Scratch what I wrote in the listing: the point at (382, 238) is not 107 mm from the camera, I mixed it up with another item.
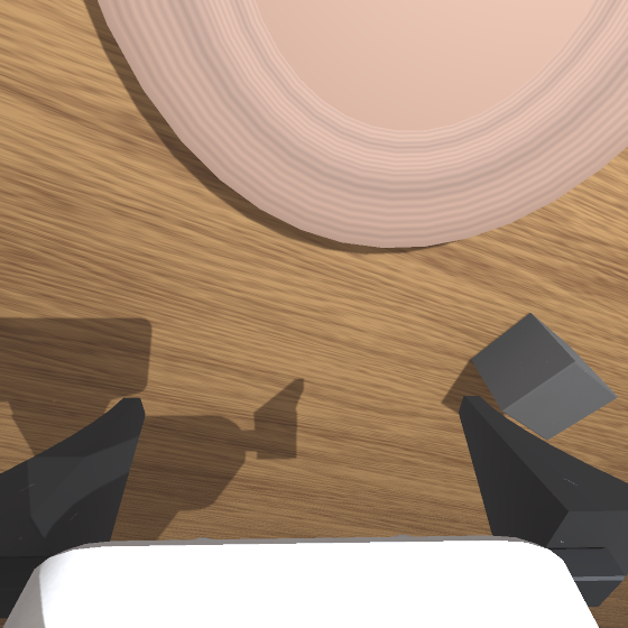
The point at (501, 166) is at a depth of 178 mm.
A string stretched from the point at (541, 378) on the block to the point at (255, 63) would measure 210 mm.
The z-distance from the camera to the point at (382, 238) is 190 mm.
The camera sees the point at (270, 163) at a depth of 170 mm.
